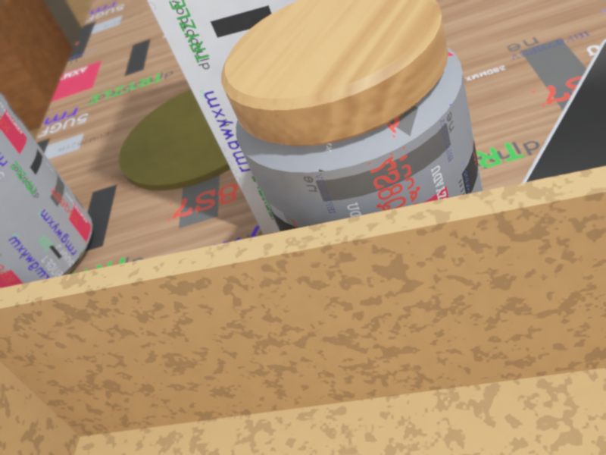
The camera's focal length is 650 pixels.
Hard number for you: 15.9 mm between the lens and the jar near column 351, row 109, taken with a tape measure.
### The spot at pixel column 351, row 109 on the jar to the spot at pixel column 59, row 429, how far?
Approximately 15.8 centimetres

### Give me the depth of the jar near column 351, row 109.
15.9 mm can't be right. It looks like about 15.9 centimetres.

